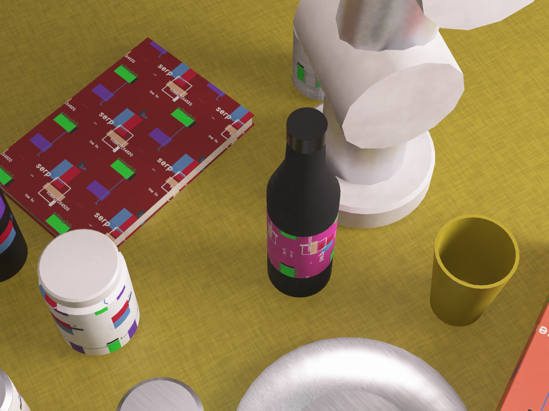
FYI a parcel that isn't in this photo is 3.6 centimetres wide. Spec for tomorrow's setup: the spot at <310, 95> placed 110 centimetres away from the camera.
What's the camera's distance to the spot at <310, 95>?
97.8 centimetres
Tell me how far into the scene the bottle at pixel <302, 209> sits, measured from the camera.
74.5 centimetres
